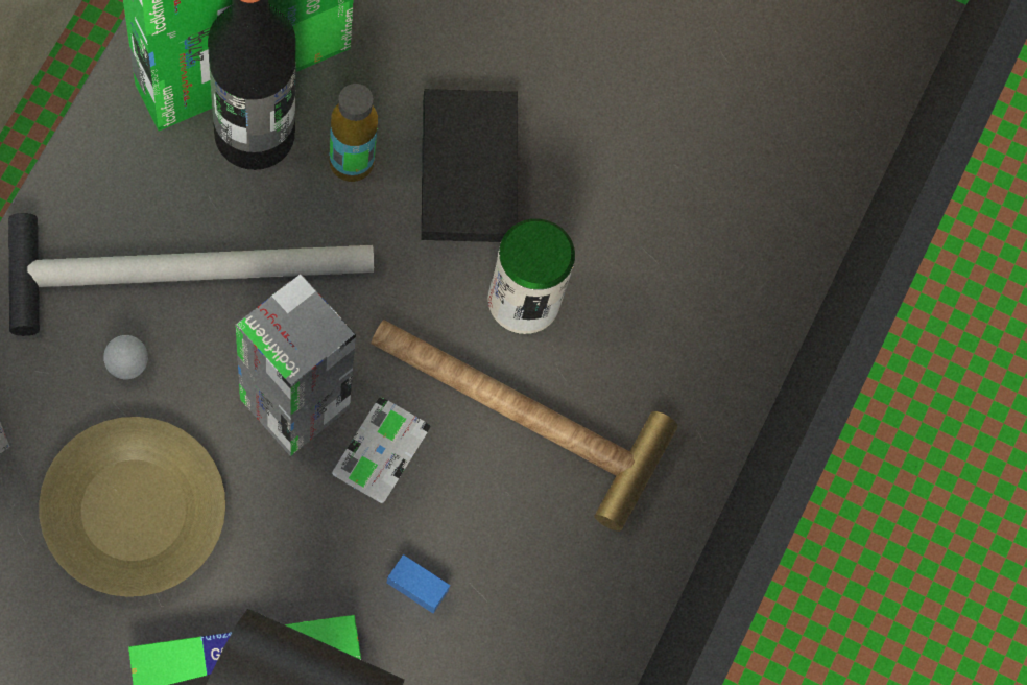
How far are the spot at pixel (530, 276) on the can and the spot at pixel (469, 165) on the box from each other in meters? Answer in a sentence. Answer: Going straight from the spot at pixel (530, 276) on the can to the spot at pixel (469, 165) on the box covers 0.18 m.
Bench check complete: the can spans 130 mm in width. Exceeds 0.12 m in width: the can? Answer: yes
